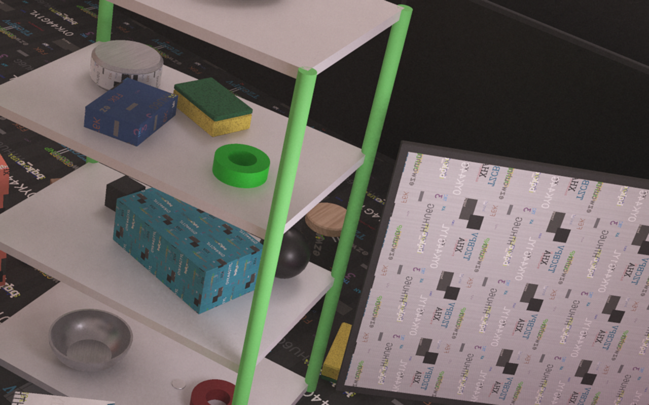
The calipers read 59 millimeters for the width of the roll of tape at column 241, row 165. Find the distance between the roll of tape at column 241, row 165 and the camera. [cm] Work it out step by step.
Actual span = 5.9 cm (given)
Edge pixels: (213, 161), (268, 170)
Span in the image = sqrt((268 - 213)**2 + (170 - 161)**2) = 56 px
Focal length ~ 1040 px
Distance = focal length * actual span / span in the image = 1040 * 5.9 / 56 = 109.6 cm
